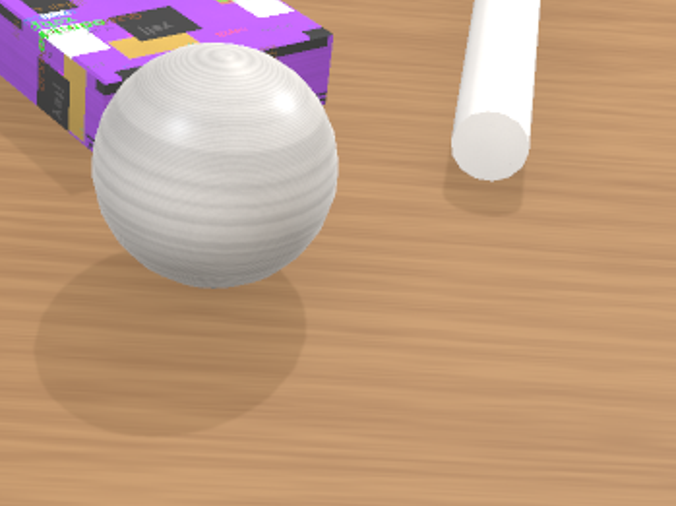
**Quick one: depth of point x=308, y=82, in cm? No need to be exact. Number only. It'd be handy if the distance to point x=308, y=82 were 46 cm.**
56

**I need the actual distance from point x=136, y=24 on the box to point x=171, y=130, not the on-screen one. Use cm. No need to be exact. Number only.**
13

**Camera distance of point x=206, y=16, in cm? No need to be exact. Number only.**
56

